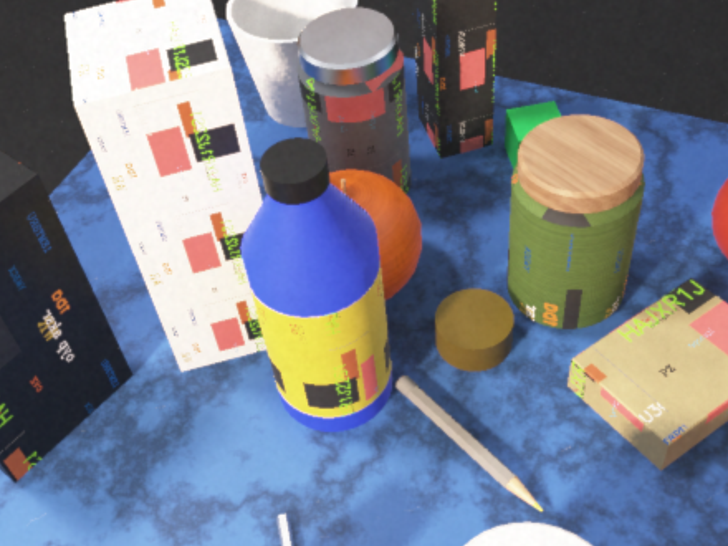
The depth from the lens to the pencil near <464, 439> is 510 millimetres.
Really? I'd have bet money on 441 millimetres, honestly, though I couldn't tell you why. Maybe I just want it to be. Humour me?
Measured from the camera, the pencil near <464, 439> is 510 millimetres away.
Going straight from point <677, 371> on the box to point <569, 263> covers 78 millimetres.
